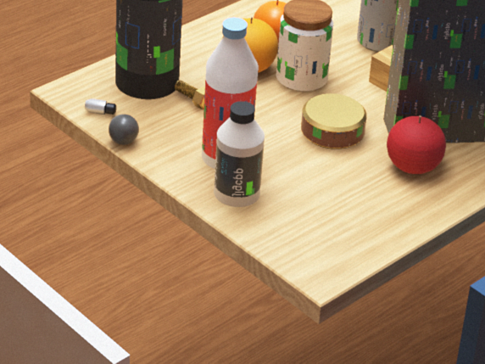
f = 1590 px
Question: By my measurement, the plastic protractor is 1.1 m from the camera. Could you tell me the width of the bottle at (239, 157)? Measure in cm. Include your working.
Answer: Distance ≈ 192.7 cm
Endpoints: (216, 152), (263, 155)
Span in pixels = √((263 − 216)² + (155 − 152)²) = 47 px
Physical span = distance × span in pixels / focal length = 192.7 × 47 / 1590 = 5.7 cm
